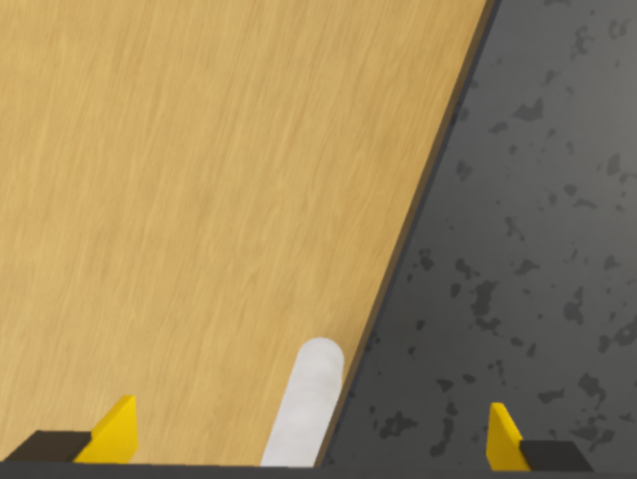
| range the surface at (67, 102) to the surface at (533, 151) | 0.975m. |
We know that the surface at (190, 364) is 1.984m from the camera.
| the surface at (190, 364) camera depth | 1.984m. |
